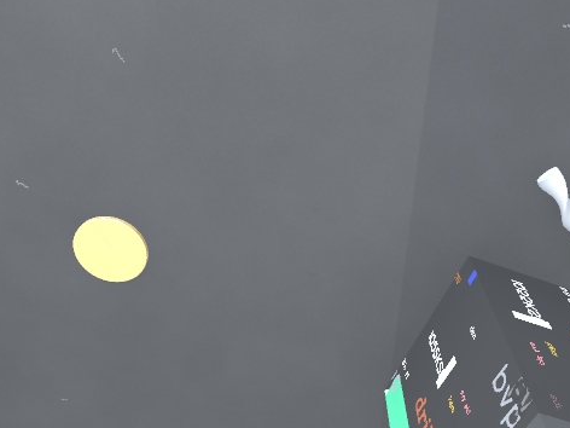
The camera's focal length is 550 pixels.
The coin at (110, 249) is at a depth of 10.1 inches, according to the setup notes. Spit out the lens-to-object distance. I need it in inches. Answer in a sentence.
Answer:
That's 10.1 inches.
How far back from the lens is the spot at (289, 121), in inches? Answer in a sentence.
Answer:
That's 8.9 inches.
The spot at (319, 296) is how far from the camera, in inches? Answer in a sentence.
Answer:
It's 10.5 inches away.
